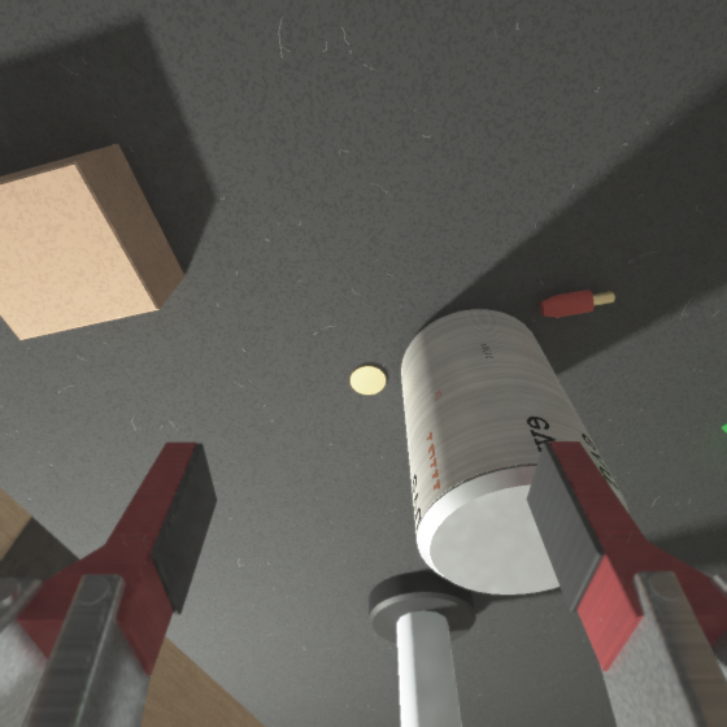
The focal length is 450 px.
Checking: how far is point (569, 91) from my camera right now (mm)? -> 175
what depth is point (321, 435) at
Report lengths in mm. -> 283
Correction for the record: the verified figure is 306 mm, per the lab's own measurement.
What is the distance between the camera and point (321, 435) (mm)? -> 306
